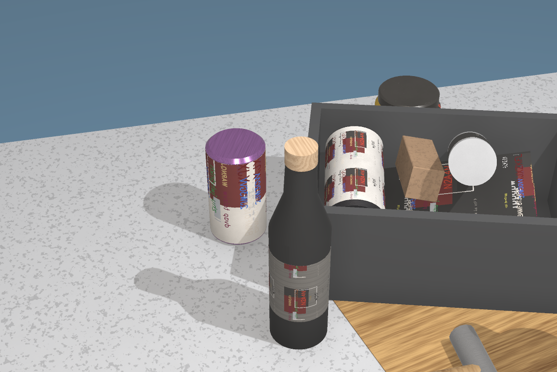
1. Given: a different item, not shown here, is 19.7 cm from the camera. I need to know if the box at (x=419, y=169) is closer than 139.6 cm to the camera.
Yes.
